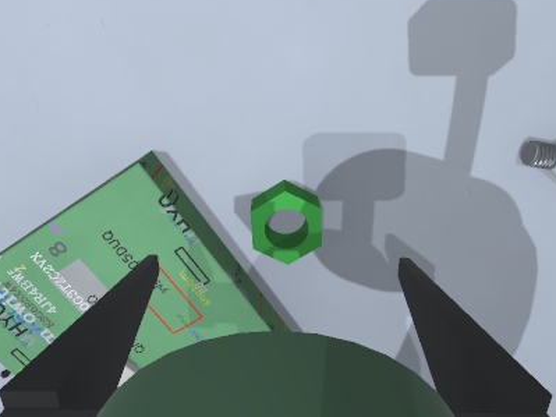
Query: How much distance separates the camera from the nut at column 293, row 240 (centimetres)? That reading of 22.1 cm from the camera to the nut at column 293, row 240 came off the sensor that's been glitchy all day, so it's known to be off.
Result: 25.4 cm
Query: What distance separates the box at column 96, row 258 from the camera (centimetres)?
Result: 23.8 cm
